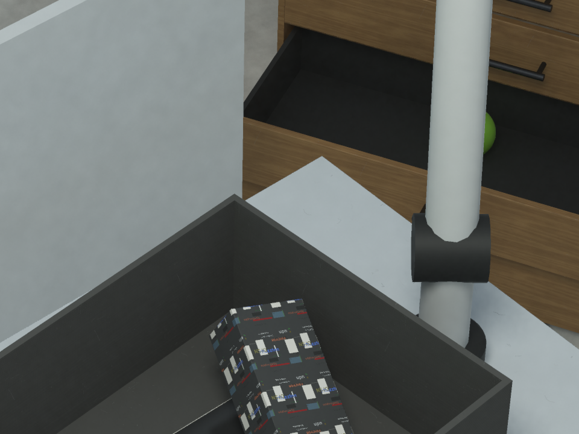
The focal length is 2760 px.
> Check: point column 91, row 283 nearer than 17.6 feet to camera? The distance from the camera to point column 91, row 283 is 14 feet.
yes
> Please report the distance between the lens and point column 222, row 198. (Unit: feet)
~14.4 feet
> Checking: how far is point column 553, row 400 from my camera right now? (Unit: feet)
~12.4 feet
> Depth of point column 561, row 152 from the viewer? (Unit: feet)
~16.9 feet
